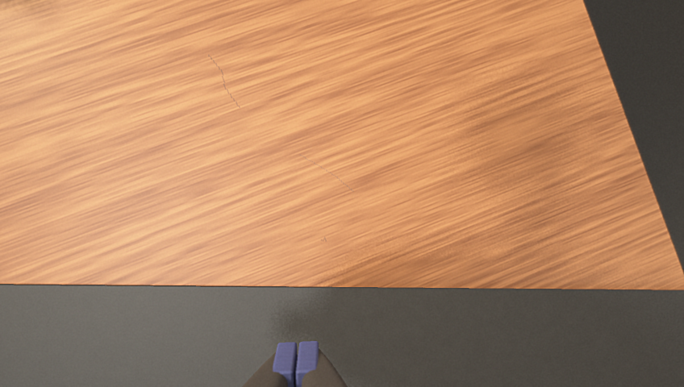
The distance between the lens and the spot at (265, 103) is 177 mm.
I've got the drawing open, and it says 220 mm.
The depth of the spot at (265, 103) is 220 mm.
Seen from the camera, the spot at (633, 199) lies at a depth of 236 mm.
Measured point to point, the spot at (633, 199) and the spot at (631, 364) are 88 mm apart.
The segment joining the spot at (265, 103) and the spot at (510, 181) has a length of 134 mm.
